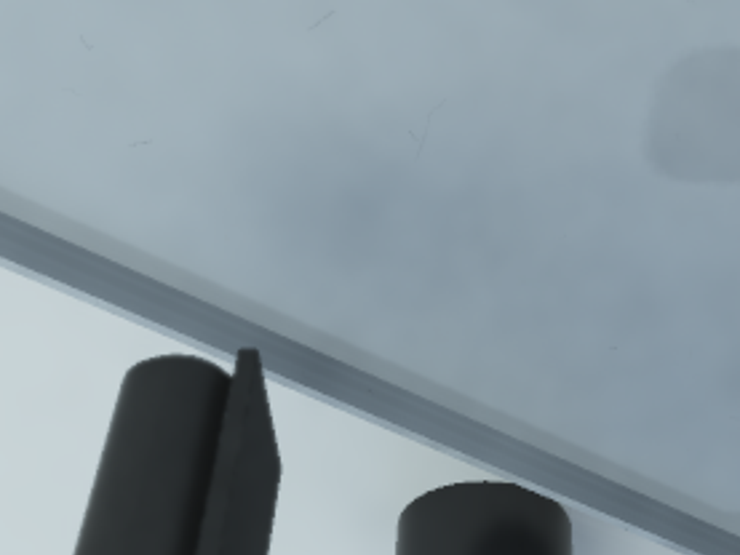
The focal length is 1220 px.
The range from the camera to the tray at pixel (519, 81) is 16.2 centimeters.
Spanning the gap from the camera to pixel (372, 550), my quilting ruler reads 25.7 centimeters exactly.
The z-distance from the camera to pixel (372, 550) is 25.7 centimeters.
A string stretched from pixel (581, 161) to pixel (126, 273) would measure 7.3 centimeters.
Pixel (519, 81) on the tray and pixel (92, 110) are 5.9 centimeters apart.
